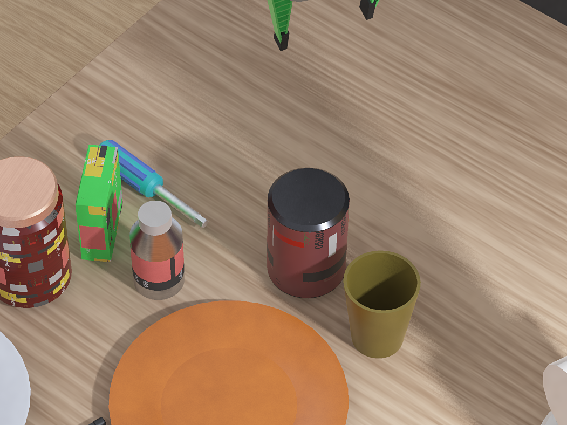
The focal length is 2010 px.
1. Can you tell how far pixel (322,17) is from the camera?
Depth: 2.09 metres.
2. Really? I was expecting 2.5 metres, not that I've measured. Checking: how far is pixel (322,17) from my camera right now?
It's 2.09 metres away.
